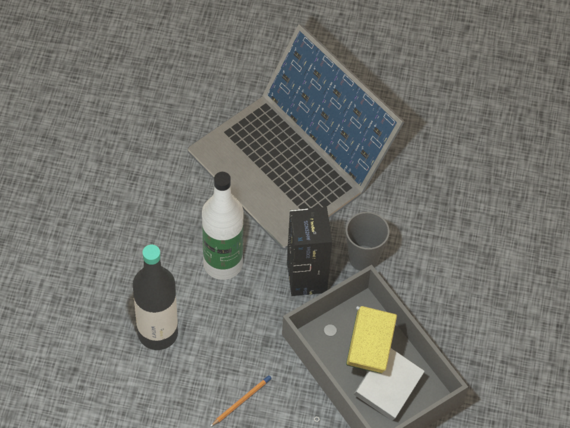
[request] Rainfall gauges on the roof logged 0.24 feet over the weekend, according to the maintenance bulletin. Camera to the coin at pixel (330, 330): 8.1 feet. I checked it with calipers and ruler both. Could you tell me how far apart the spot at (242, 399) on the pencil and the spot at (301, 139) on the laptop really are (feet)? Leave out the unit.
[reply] 1.5
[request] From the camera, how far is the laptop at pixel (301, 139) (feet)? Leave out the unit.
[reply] 8.6
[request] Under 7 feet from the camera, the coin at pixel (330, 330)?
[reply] No.
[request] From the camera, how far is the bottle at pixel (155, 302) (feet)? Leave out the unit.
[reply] 7.6
